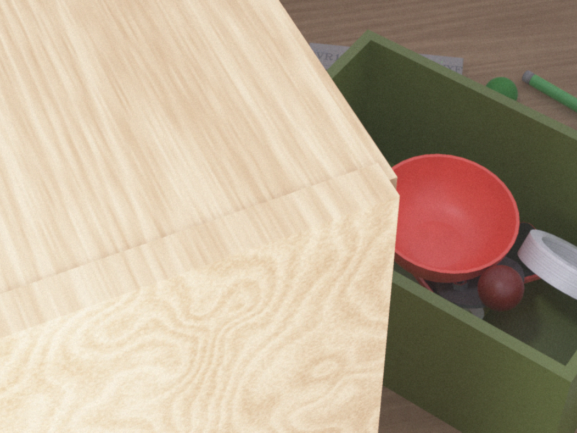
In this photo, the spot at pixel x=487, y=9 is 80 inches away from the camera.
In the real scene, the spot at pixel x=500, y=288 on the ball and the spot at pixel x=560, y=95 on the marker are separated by 20.1 inches, point to point.
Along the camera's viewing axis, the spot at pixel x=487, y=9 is 80 inches out.
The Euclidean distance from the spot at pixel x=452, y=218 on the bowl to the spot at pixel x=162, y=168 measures 41.8 inches.
